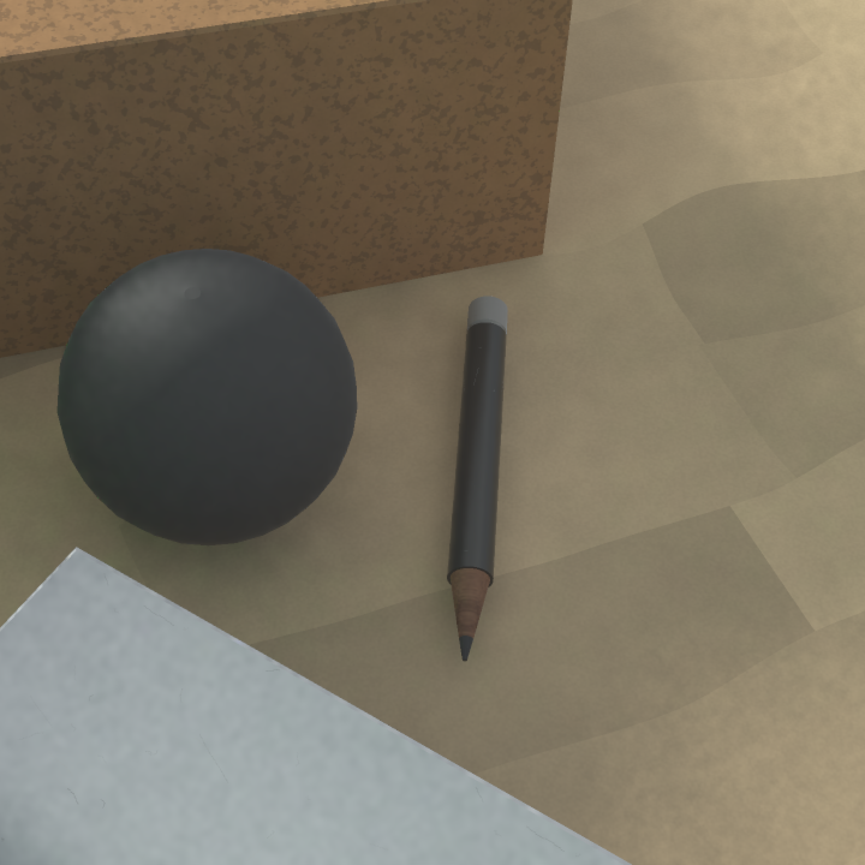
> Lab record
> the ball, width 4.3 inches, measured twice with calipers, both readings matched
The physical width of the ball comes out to 4.3 inches.
